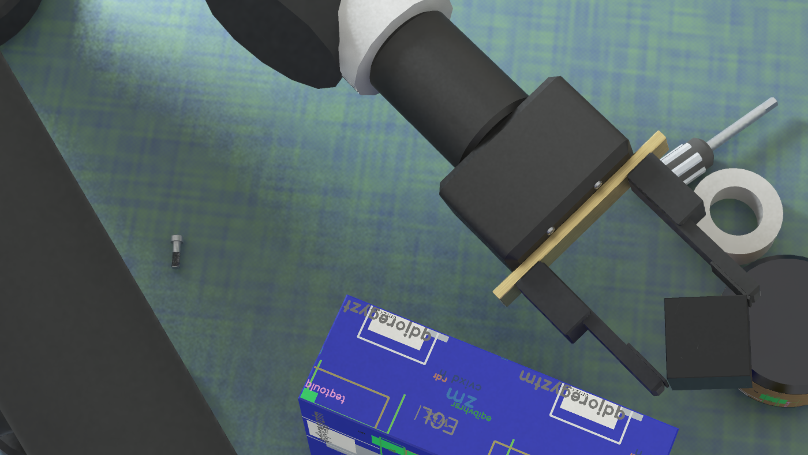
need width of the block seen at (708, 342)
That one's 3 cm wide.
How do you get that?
Actual size = 3.0 cm (from the question)
There's nothing to calculate: the width is 3.0 cm.
